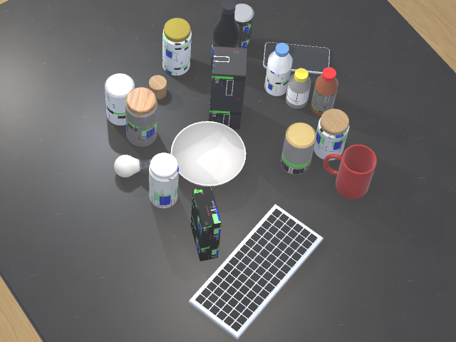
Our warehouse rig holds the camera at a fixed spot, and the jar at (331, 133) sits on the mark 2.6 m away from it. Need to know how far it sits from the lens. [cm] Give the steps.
Depth ≈ 260.0 cm (your figure)
So the depth is 260.0 cm.
